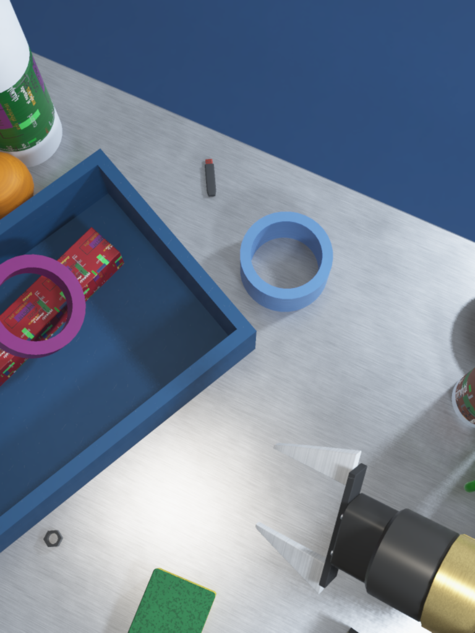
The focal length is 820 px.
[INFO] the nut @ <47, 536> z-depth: 0.826 metres.
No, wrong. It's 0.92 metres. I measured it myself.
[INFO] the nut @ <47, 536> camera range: 0.92 metres.
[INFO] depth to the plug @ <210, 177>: 1.042 metres.
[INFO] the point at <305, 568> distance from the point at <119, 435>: 0.251 metres.
